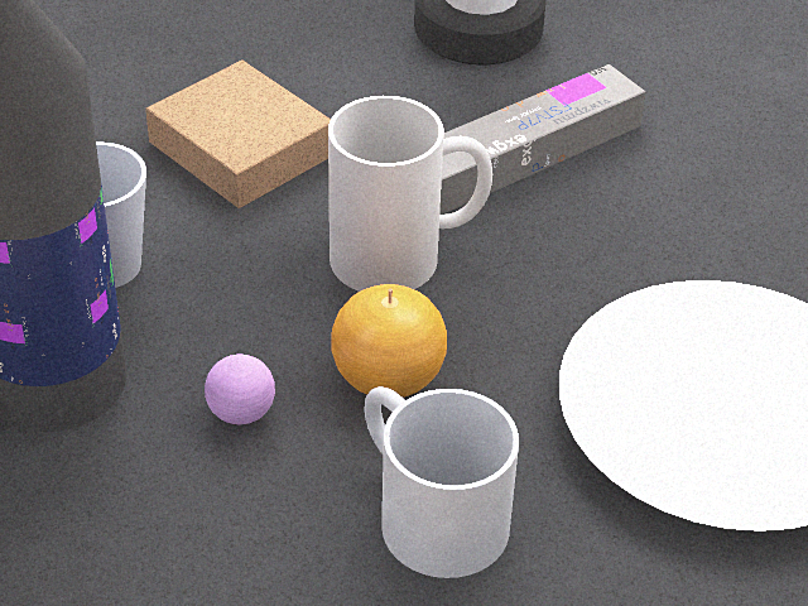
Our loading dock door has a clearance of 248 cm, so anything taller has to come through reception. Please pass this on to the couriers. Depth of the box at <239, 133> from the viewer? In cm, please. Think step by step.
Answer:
True size ≈ 10.8 cm
Edges: (185, 90), (298, 174)
Size in pixels = sqrt((298 - 185)^2 + (174 - 90)^2) = 141 px
Focal length ≈ 1650 px
Depth = focal length * true size / size in pixels = 1650 * 10.8 / 141 = 126.4 cm
